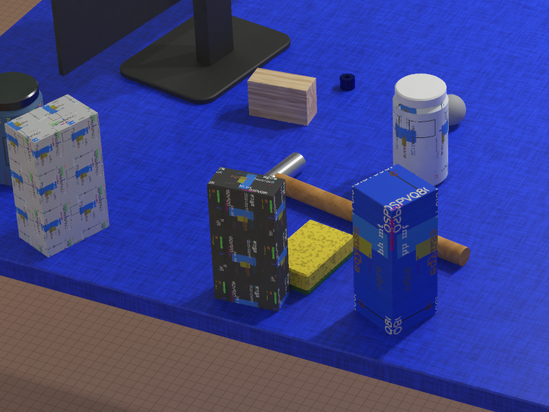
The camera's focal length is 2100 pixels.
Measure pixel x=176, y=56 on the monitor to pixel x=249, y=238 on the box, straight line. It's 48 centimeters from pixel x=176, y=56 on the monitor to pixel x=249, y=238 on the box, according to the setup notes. 48 centimeters
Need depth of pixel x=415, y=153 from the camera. around 214 centimeters
